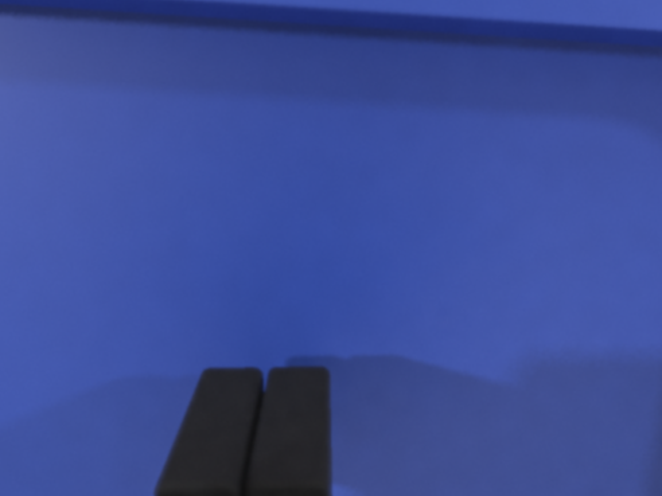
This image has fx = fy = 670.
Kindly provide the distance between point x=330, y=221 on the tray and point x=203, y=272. ~0.9 inches
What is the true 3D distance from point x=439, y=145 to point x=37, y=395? ~3 inches
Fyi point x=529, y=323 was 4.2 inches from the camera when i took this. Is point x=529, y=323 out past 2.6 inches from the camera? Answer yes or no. yes
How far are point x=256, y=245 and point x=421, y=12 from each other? ~1.7 inches
